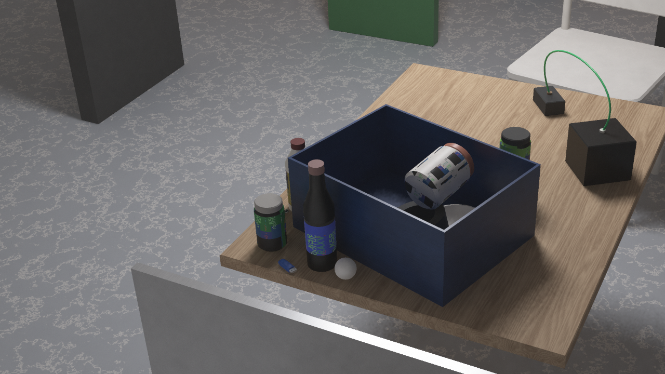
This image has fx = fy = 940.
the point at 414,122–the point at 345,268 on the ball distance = 1.3 feet
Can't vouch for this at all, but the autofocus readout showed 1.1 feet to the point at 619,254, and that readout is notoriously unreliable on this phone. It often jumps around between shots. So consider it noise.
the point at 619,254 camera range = 9.5 feet
